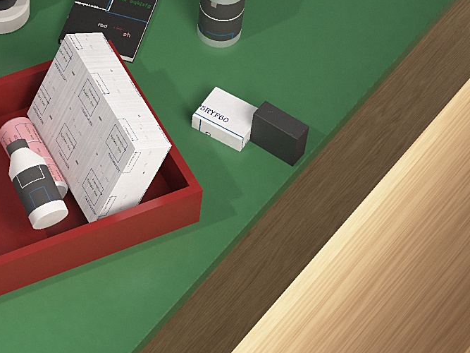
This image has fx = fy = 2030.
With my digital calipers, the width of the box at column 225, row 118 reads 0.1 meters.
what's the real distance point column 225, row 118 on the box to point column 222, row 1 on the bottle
0.21 meters.
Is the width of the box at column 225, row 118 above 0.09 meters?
Yes.
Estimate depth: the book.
3.73 meters.
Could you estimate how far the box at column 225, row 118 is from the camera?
3.56 meters.
